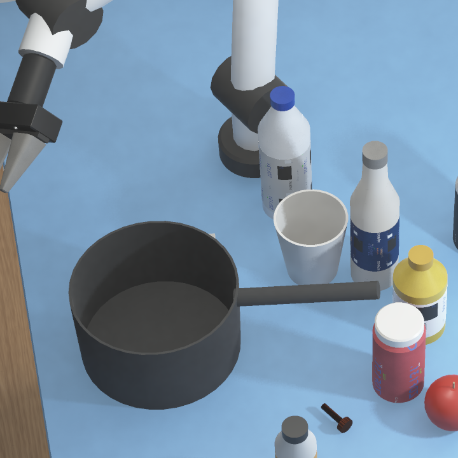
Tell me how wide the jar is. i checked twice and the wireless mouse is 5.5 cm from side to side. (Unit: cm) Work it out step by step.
Distance from the camera ~ 248.7 cm
Edges: (372, 352), (425, 352)
Size in the image = 425 - 372 = 53 px
Focal length ~ 2140 px
Actual size = distance from the camera * size in the image / focal length = 248.7 * 53 / 2140 = 6.2 cm
